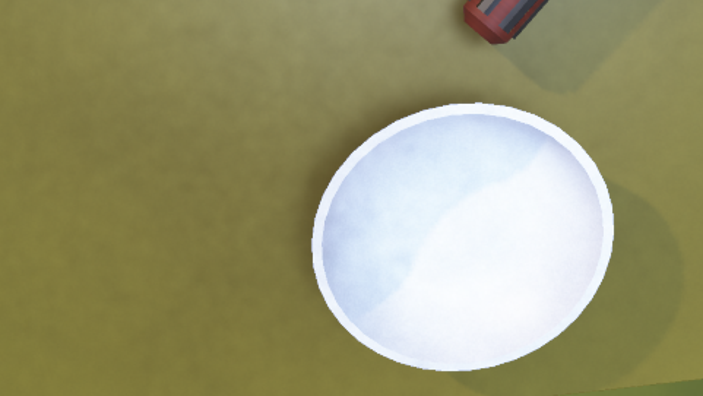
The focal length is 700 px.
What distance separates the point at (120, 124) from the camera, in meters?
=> 0.221
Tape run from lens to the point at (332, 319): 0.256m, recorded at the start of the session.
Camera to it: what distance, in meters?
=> 0.256
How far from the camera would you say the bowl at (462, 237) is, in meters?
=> 0.239
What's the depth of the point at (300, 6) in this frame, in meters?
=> 0.212
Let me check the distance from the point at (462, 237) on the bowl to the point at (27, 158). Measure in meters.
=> 0.149
